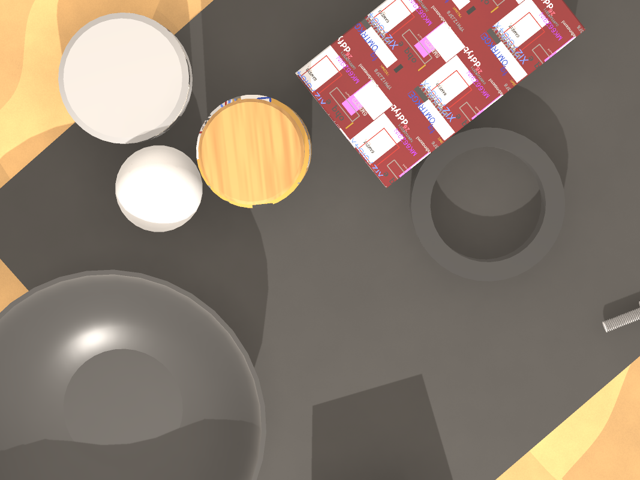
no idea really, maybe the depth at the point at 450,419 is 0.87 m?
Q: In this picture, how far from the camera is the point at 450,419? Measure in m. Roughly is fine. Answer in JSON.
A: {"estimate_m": 1.11}
